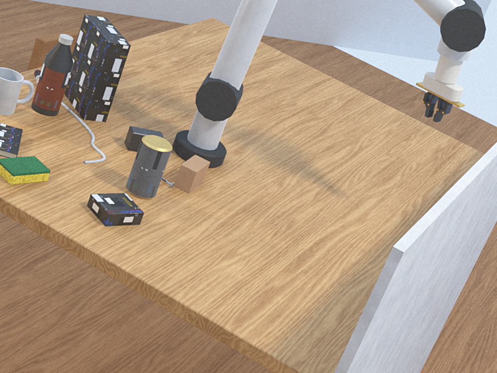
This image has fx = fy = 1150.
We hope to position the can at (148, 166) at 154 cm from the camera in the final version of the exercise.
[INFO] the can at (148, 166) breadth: 6 cm
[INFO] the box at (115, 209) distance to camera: 226 cm
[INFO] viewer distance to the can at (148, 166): 237 cm
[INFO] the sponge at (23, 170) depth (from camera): 228 cm
